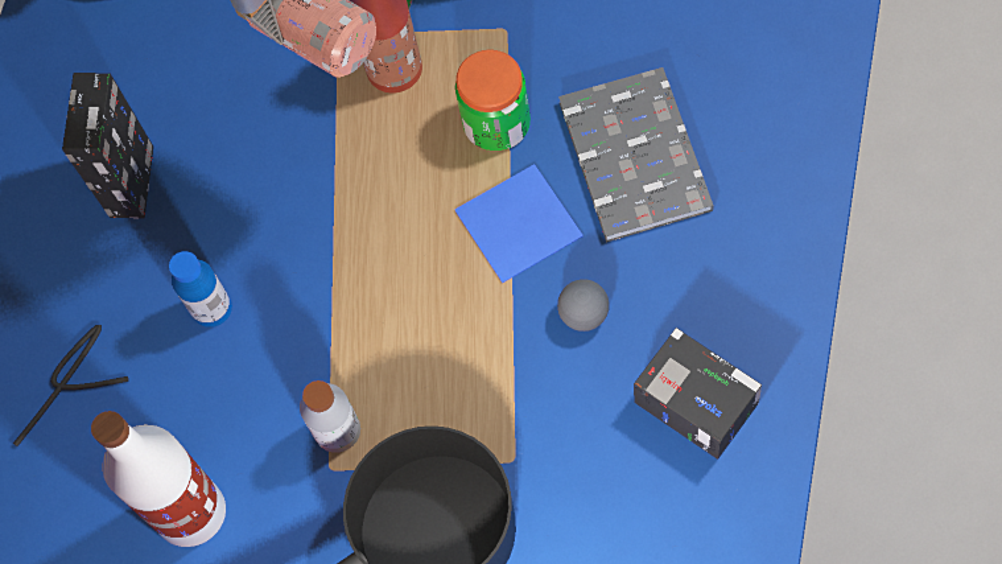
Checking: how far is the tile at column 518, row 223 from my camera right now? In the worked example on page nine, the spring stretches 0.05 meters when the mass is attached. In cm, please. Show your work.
Physical size: about 10.4 cm
Endpoints: (478, 246), (557, 200)
Size in the image = sqrt((557 - 478)^2 + (246 - 200)^2) = 91 px
Focal length: about 1760 px
Depth = focal length * physical size / size in the image = 1760 * 10.4 / 91 = 201.1 cm
